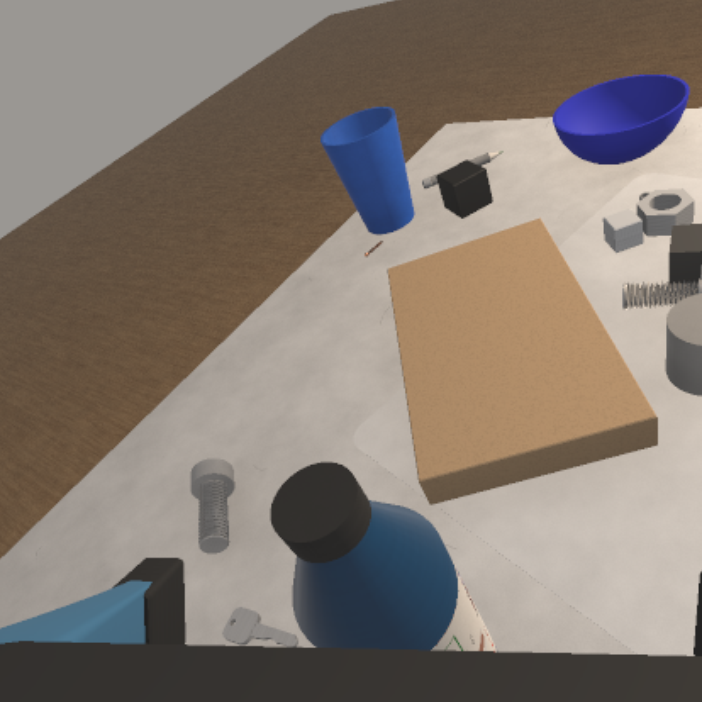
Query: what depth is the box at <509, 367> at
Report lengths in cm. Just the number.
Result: 38.7
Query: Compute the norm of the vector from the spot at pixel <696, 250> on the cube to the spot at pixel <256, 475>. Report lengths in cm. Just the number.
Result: 35.9
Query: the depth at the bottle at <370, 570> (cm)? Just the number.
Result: 18.3
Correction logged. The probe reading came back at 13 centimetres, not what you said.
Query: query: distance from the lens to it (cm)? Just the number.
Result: 13
